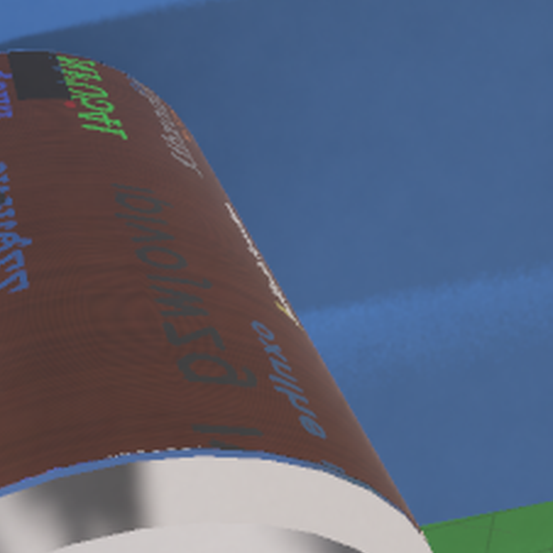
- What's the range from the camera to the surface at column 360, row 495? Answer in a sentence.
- The depth of the surface at column 360, row 495 is 92mm.
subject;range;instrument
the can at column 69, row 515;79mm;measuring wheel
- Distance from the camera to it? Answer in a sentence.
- Relative to the camera, the can at column 69, row 515 sits at a depth of 79mm.
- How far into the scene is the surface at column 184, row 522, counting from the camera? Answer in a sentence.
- The distance from the camera to the surface at column 184, row 522 is 82mm.
